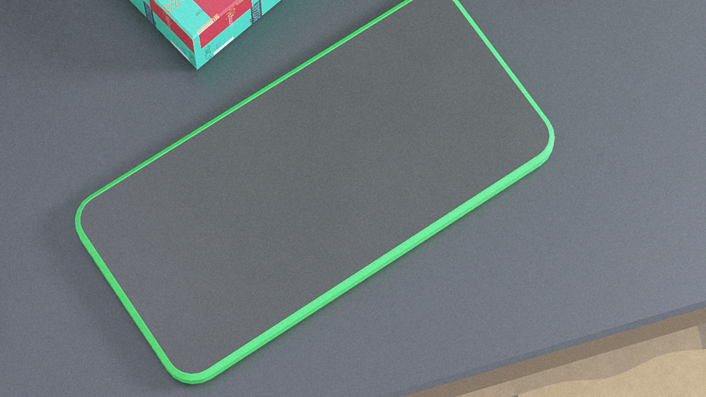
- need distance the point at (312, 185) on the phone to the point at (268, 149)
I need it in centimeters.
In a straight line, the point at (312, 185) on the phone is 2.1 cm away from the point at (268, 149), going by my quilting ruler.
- I'll go with the given 2.1 cm.
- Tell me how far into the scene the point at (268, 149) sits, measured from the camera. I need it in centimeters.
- 72.4 cm.
